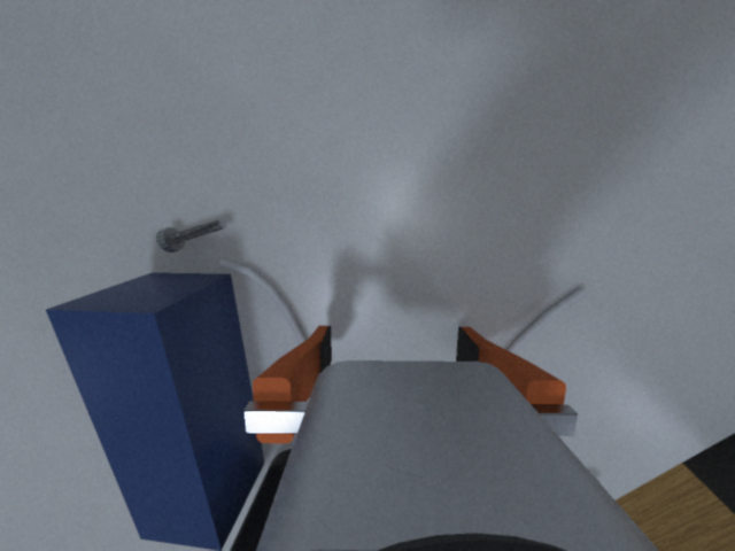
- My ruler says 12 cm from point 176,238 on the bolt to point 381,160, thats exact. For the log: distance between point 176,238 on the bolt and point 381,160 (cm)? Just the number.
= 12
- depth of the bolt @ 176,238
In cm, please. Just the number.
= 15.3
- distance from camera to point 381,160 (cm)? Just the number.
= 13.7
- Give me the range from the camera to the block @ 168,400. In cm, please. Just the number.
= 12.9
